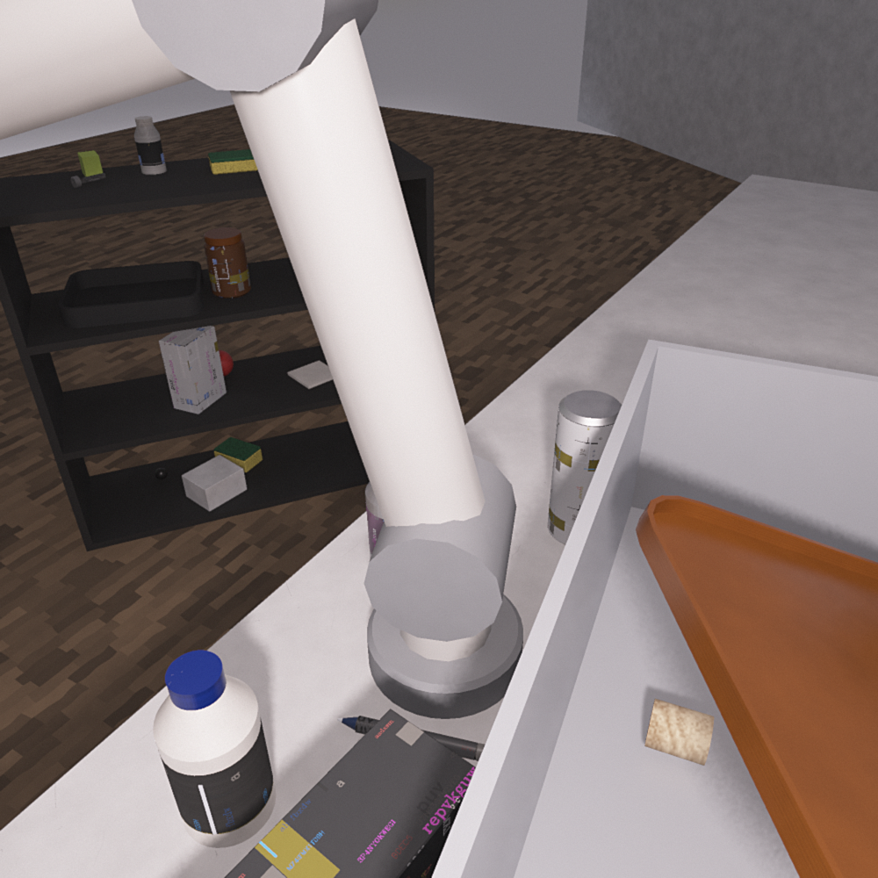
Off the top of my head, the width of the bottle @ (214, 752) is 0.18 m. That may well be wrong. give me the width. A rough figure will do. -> About 0.06 m
